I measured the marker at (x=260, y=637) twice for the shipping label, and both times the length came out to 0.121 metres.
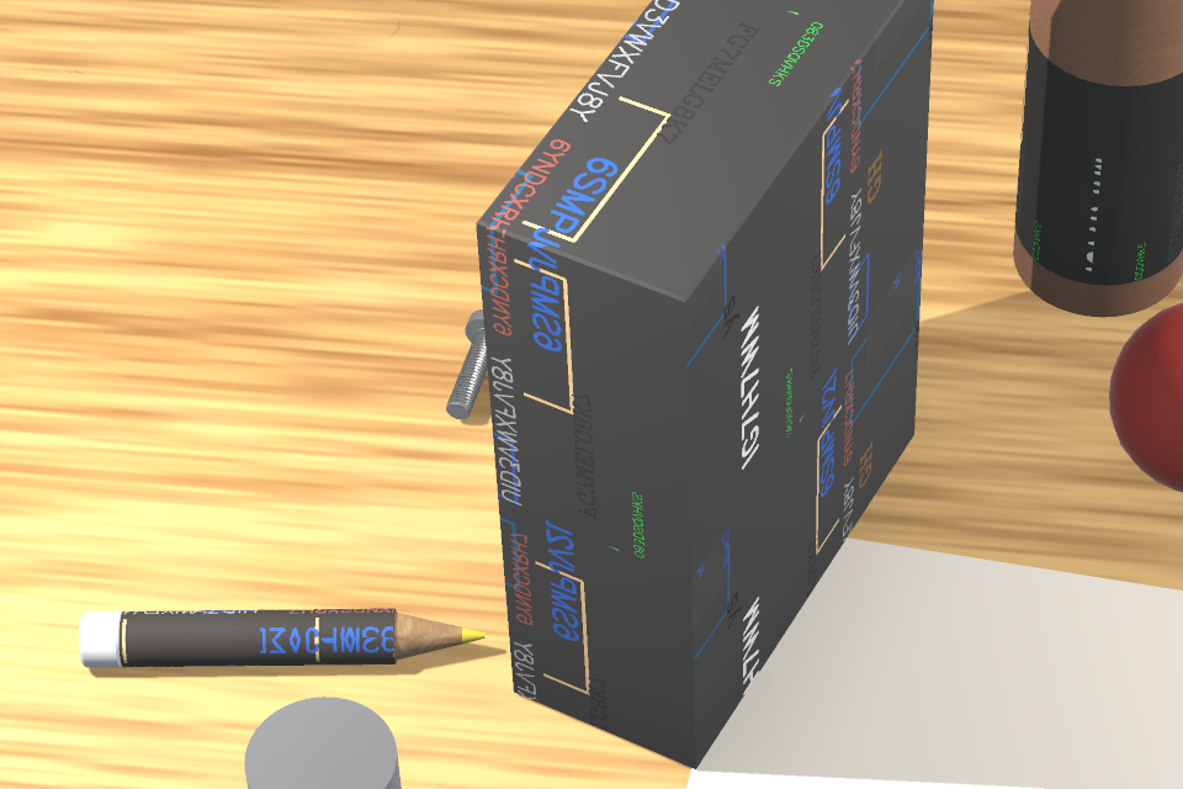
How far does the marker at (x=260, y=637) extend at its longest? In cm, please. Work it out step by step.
Real size ≈ 12.1 cm (from the question)
Answer: 12.1 cm
